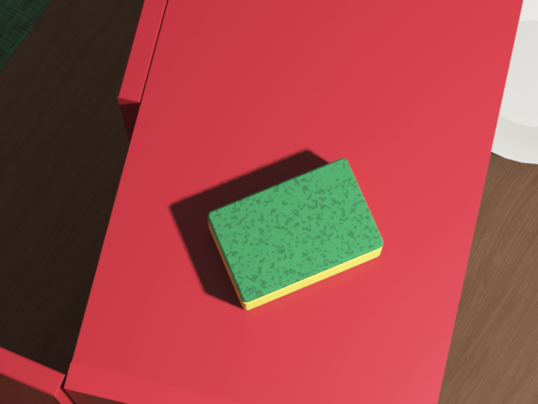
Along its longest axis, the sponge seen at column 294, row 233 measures 88 mm.
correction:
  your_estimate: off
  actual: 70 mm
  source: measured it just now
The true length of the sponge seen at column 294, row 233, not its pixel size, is 70 mm.
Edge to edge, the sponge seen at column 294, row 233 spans 48 mm.
